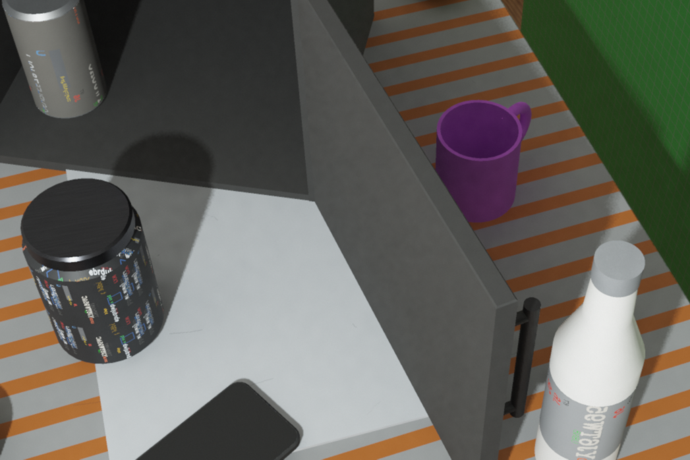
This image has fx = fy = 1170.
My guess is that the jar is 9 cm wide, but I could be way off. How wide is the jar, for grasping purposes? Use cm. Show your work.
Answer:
Depth ≈ 84.8 cm
Edge pixels: (39, 292), (147, 249)
Apparent span = sqrt((147 - 39)^2 + (292 - 249)^2) = 116 px
Real span = depth * apparent span / focal length = 84.8 * 116 / 1170 = 8.4 cm
